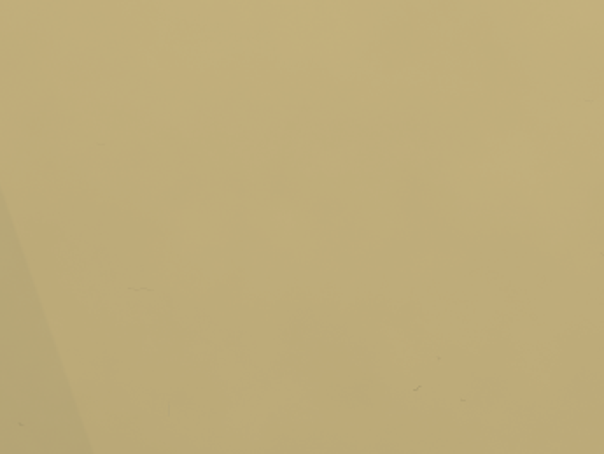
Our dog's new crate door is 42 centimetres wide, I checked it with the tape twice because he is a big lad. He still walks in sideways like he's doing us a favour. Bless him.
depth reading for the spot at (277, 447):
64.2 centimetres.
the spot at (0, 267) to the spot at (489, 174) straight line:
16.9 centimetres.
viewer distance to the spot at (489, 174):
58.1 centimetres.
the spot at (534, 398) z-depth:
61.4 centimetres.
